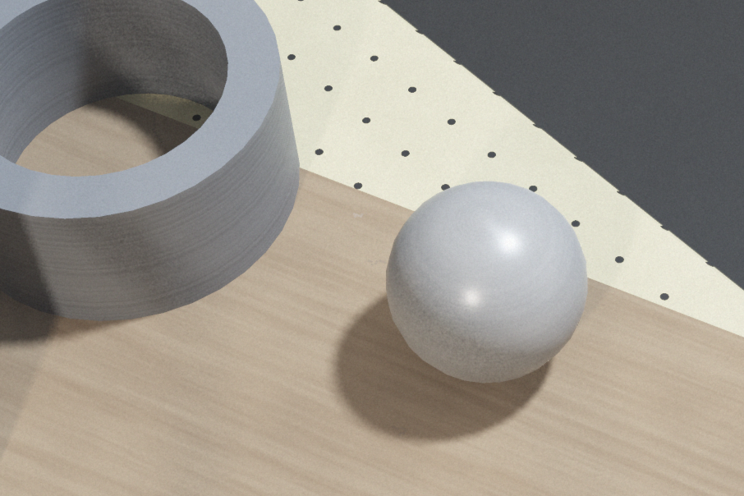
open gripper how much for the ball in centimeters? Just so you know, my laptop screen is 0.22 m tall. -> 5.5 centimetres, roughly.
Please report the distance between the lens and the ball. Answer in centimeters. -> 52.8 centimetres or so.
